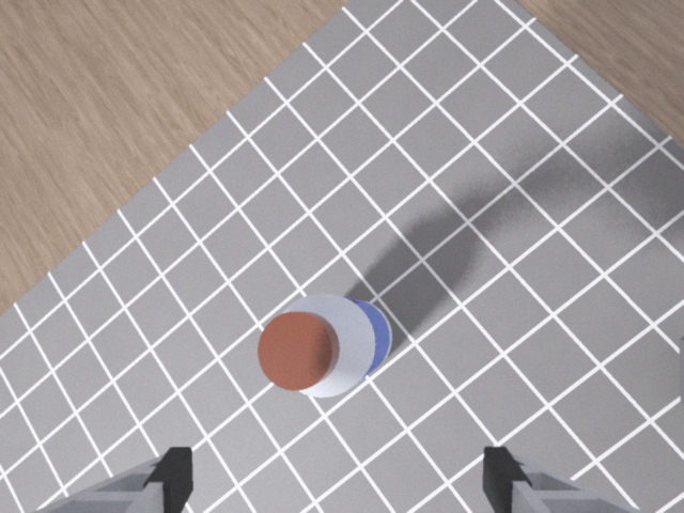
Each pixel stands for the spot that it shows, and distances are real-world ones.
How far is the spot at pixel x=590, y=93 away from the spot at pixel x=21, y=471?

Roughly 18.9 inches.

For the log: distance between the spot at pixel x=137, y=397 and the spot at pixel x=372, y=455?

Roughly 6.8 inches.

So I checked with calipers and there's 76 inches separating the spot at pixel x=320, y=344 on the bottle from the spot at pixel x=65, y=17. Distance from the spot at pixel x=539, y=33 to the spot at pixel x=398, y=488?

Roughly 11.9 inches.

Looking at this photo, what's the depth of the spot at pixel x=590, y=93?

Roughly 11.1 inches.

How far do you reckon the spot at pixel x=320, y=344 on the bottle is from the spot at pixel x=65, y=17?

76 inches.

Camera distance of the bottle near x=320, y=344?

Roughly 6.6 inches.

